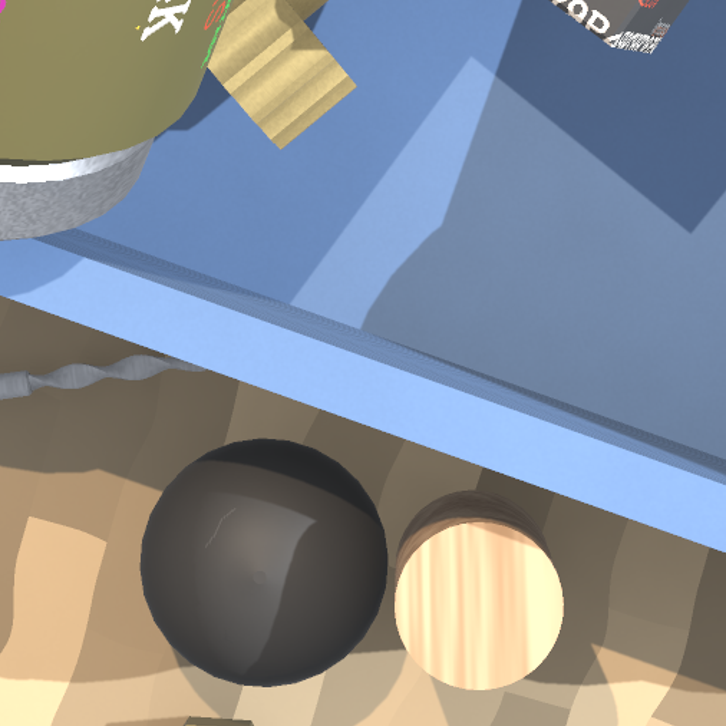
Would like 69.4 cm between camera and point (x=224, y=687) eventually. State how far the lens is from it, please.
Approx. 66.7 cm
